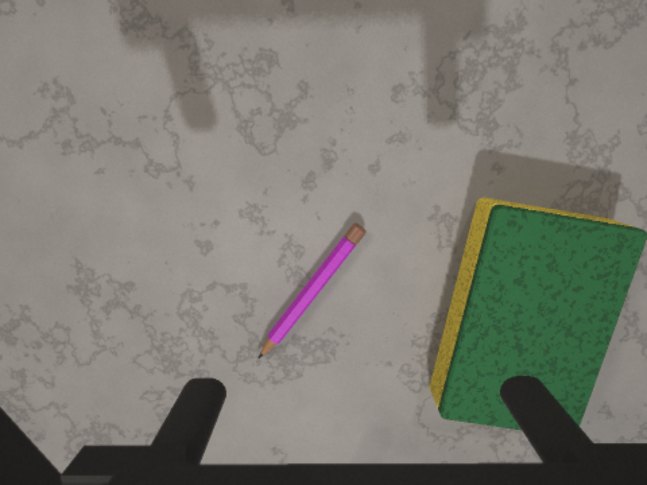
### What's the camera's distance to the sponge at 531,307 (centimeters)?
20.9 centimeters

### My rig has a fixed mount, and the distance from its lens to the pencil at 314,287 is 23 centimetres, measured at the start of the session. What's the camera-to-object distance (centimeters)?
23 centimeters

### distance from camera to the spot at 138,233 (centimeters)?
23.1 centimeters

